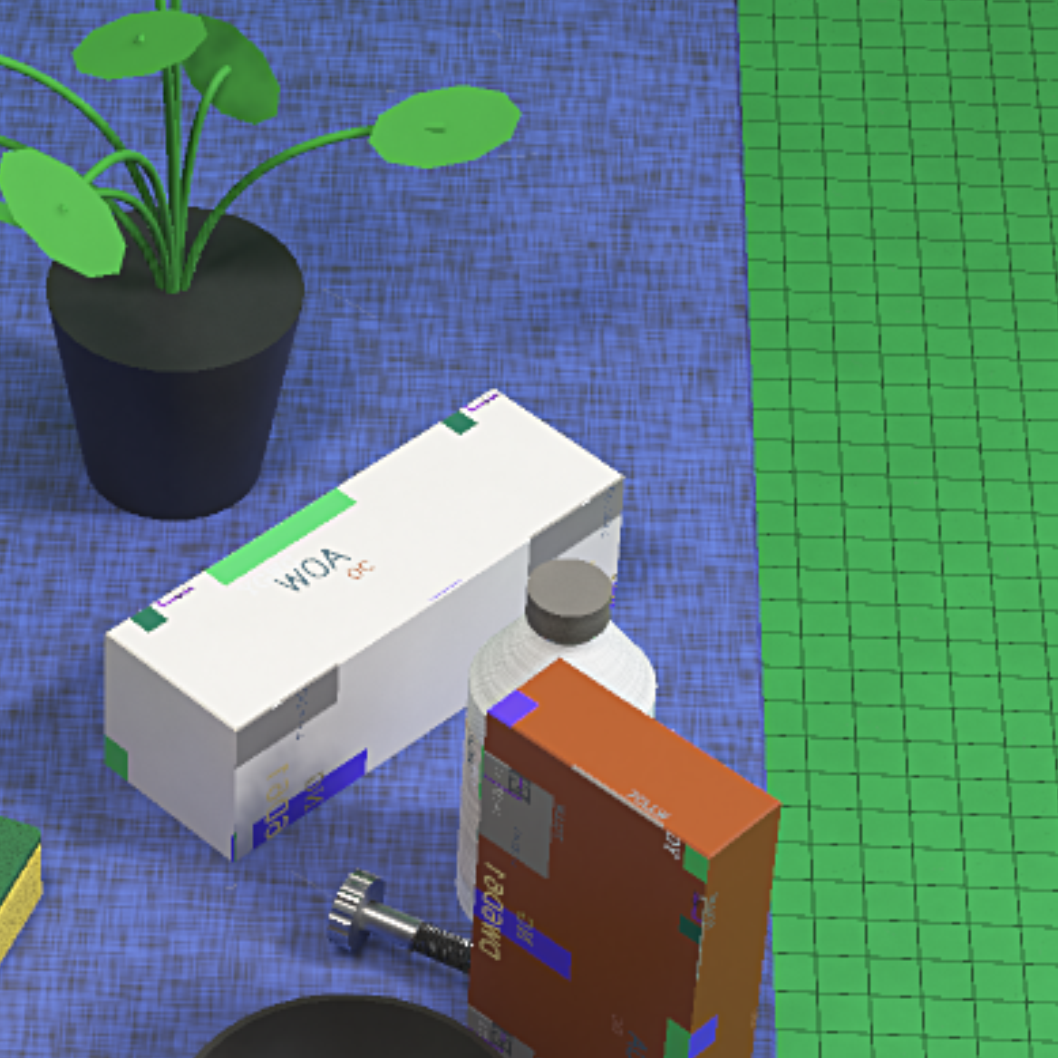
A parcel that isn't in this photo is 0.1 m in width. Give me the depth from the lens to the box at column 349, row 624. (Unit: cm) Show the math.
True span ≈ 9.6 cm
Edges: (294, 514), (434, 724)
Span in the image = √((434 - 294)² + (724 - 514)²) = 252 px
Focal length ≈ 5500 px
Depth = focal length · true span / span in the image = 5500 · 9.6 / 252 = 209.5 cm
